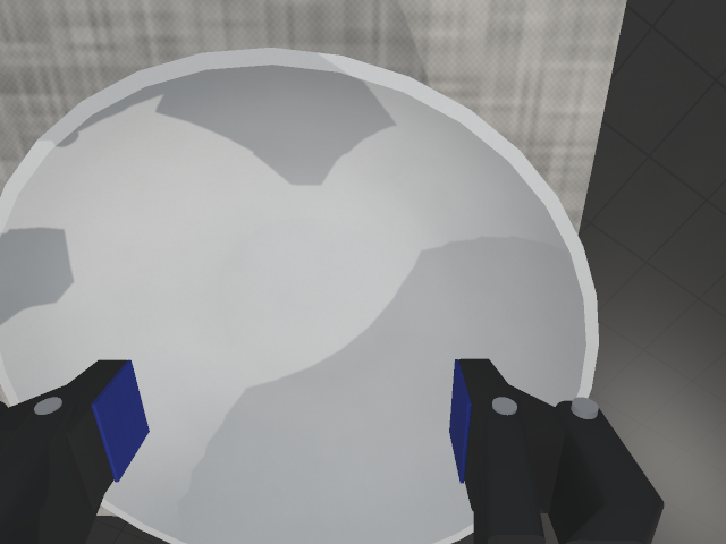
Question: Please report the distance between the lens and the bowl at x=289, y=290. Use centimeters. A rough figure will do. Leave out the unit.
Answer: 15

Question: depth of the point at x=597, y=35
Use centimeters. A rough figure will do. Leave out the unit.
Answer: 12

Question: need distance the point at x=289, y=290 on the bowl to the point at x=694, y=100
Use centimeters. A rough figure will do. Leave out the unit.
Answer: 13

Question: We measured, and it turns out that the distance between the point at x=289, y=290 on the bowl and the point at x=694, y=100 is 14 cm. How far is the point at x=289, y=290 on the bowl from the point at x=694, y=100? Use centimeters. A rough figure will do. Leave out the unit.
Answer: 14

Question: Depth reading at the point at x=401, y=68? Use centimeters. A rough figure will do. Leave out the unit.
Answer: 14

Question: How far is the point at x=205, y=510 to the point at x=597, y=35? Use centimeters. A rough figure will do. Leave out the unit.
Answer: 20

